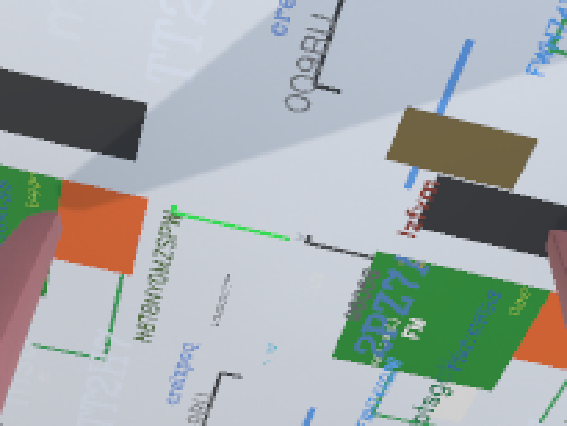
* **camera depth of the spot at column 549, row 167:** 12.2 cm
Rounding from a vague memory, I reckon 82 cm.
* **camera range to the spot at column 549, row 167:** 12.2 cm
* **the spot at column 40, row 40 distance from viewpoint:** 11.4 cm
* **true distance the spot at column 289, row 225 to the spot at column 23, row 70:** 4.3 cm
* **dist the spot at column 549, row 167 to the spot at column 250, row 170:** 4.1 cm
